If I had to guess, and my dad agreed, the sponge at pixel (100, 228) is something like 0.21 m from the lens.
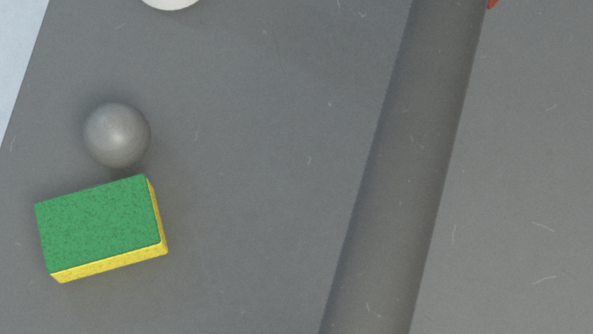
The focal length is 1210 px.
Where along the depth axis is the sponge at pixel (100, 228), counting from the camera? 0.98 m
